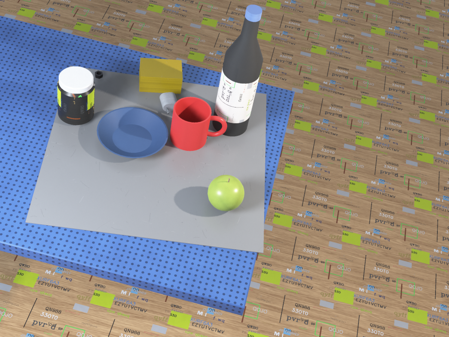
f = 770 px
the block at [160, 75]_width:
0.09 metres
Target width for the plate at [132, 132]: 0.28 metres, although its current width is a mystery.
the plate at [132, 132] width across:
0.14 metres
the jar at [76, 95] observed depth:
1.52 metres
